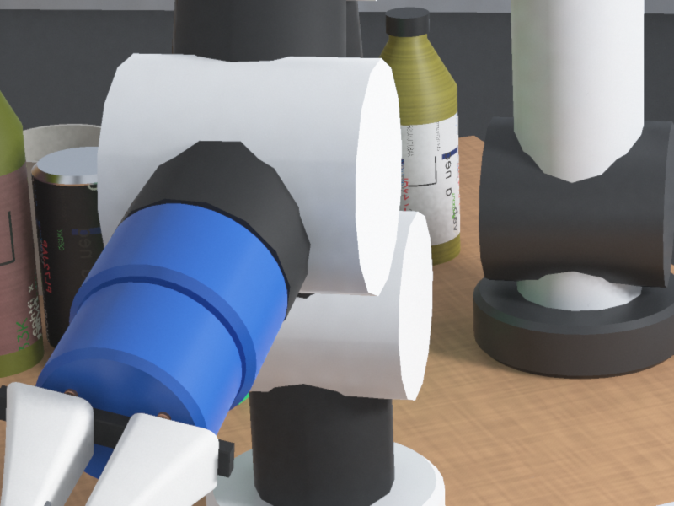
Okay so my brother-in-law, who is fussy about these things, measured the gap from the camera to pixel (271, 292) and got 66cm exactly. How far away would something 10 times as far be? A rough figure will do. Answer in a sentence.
That comes to 660cm.
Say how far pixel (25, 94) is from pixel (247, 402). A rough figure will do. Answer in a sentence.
It comes to 260cm.
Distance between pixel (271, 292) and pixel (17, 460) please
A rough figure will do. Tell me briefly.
Straight line: 10cm.
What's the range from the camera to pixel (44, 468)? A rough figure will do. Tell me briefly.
60cm from the camera.
